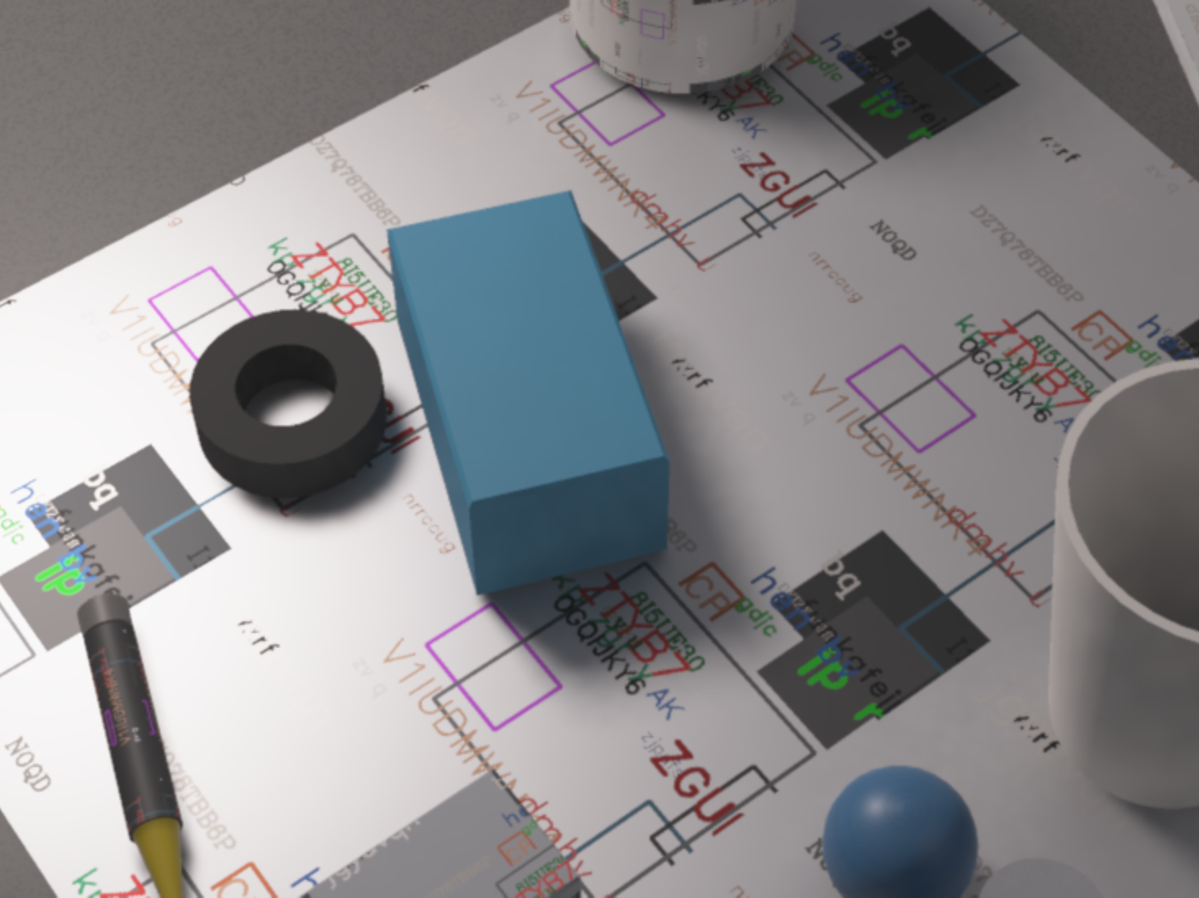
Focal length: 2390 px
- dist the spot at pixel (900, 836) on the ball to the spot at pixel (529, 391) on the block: 17 cm.
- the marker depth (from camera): 68 cm.
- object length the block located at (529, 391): 12 cm.
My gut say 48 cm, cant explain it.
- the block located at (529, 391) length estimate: 12 cm.
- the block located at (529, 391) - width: 7 cm.
